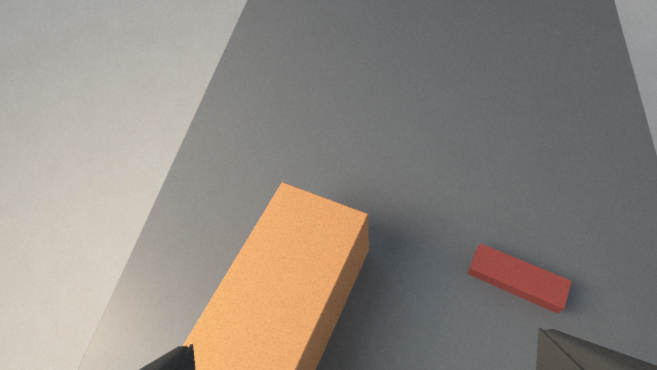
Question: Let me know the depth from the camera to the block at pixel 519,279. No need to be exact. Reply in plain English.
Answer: The distance from the camera to the block at pixel 519,279 is 15 in.

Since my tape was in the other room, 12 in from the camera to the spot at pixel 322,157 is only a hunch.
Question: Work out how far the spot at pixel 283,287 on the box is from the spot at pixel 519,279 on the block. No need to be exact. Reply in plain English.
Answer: As the crow flies, the spot at pixel 283,287 on the box to the spot at pixel 519,279 on the block is 9 in.

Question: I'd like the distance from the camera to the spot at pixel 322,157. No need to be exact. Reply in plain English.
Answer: In camera coordinates, the spot at pixel 322,157 has a depth of 19 in.

